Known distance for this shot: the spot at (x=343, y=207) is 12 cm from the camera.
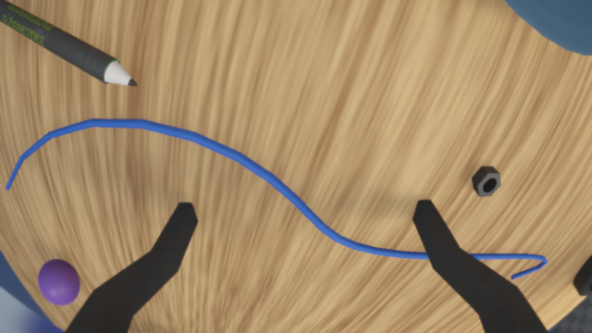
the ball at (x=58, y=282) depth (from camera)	14.1 cm.
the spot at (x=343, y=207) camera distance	12 cm.
